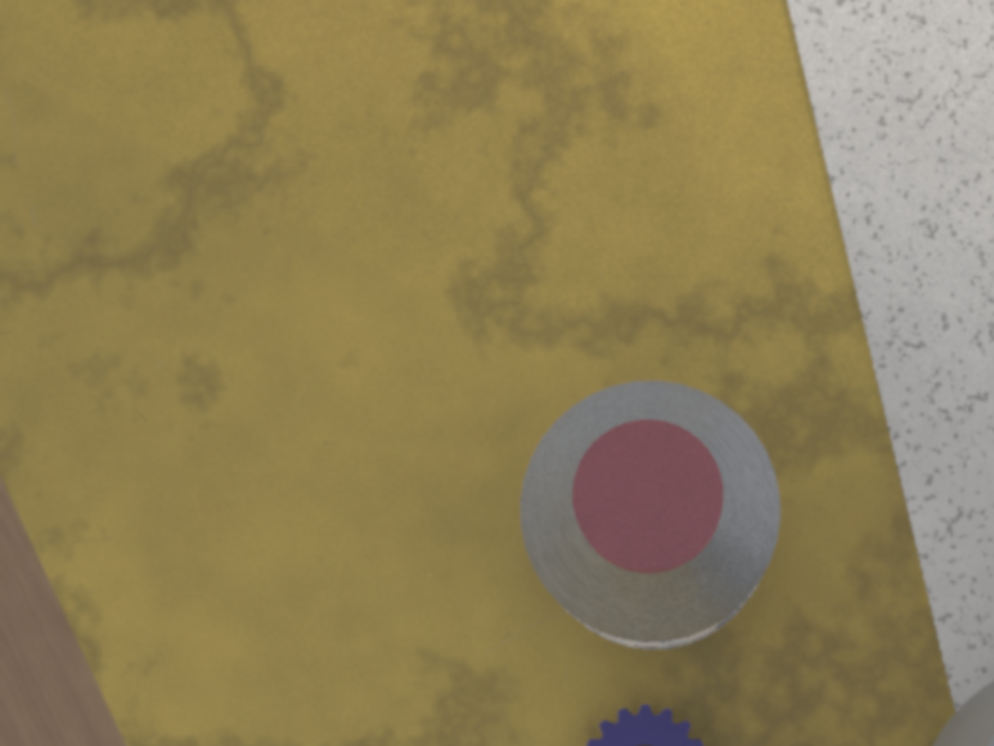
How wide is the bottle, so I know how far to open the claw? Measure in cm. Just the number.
5.5
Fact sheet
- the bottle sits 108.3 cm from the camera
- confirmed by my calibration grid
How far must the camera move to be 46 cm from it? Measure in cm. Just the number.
62.3
